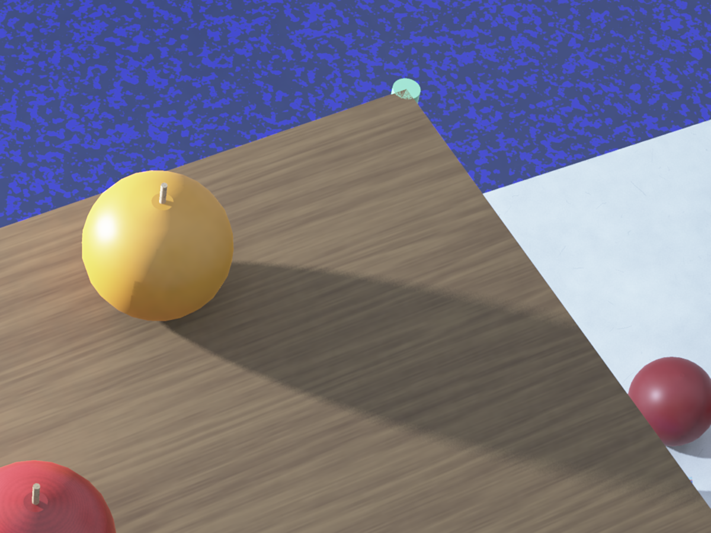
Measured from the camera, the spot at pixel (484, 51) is 313 cm away.
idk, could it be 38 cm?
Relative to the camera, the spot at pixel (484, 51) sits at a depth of 313 cm.
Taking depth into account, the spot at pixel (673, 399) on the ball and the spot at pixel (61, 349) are 67 cm apart.
